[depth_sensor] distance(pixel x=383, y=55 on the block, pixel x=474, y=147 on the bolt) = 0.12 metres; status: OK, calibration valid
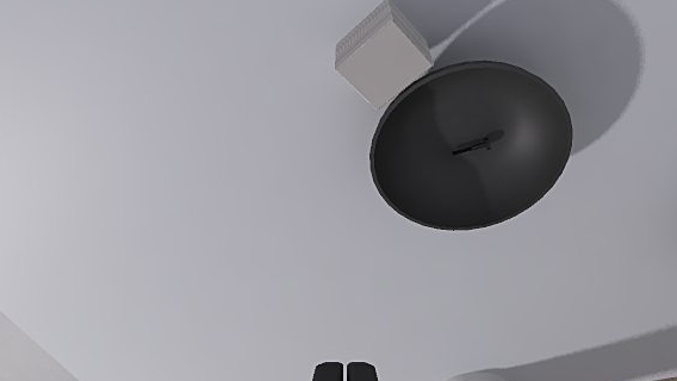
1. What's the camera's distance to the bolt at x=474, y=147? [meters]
0.391
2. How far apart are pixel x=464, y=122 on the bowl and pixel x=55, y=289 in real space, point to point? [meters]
0.427
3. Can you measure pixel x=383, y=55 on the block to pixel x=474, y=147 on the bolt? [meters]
0.12
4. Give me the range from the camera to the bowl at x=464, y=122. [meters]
0.385
